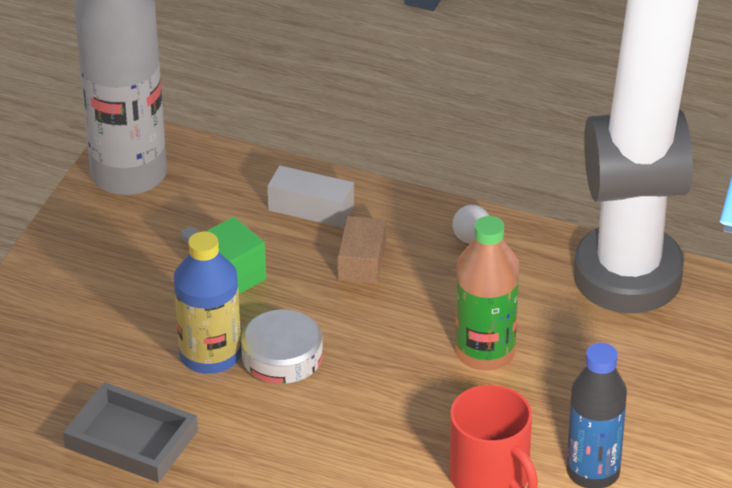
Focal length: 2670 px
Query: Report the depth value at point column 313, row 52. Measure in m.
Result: 4.34
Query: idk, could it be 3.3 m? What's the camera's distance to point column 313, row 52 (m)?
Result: 4.34
